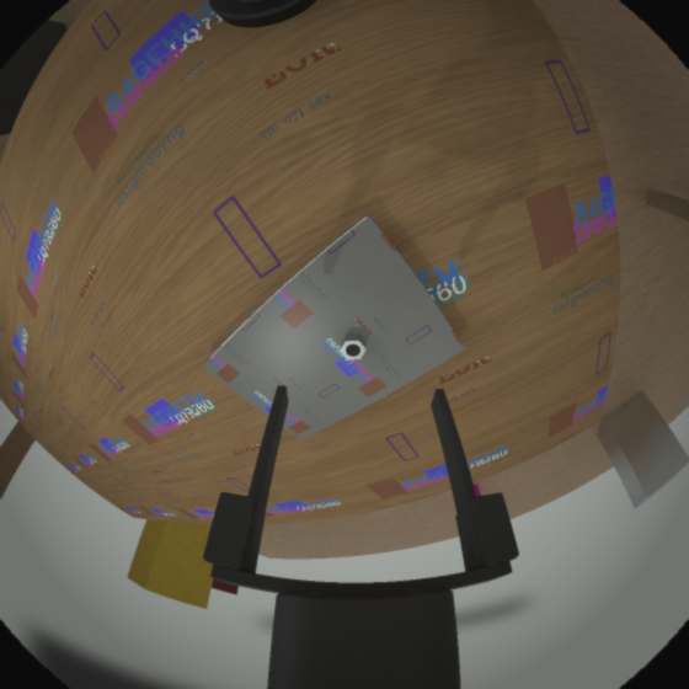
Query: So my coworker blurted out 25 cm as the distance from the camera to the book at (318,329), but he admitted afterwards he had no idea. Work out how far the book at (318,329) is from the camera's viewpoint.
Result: 23.1 cm.
